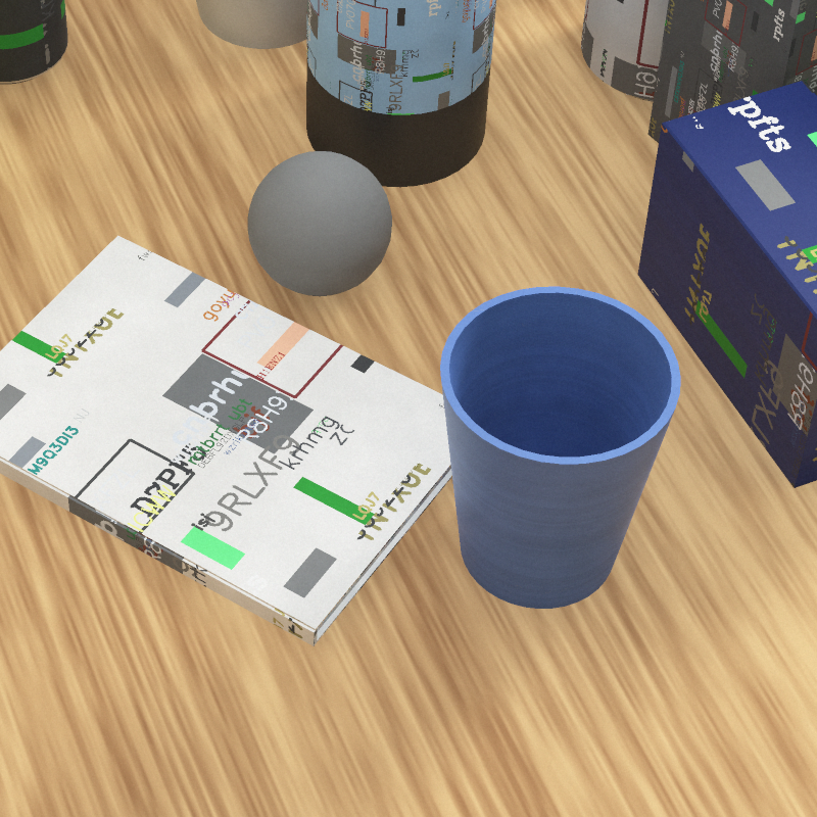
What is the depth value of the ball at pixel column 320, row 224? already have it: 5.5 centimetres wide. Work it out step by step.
True span: about 5.5 cm, as given
Opposite edges: (248, 223), (391, 223)
Span in the image = 391 - 248 = 143 px
Focal length: about 2410 px
Distance = focal length * true span / span in the image = 2410 * 5.5 / 143 = 92.7 cm
